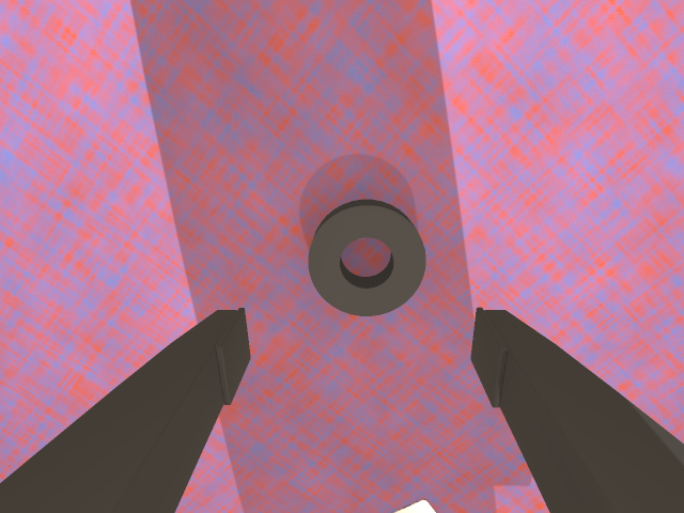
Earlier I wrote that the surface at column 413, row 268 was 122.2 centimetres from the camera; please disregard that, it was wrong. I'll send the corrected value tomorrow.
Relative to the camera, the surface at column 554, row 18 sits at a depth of 20.1 centimetres.
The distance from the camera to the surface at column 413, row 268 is 22.7 centimetres.
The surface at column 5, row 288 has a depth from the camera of 26.1 centimetres.
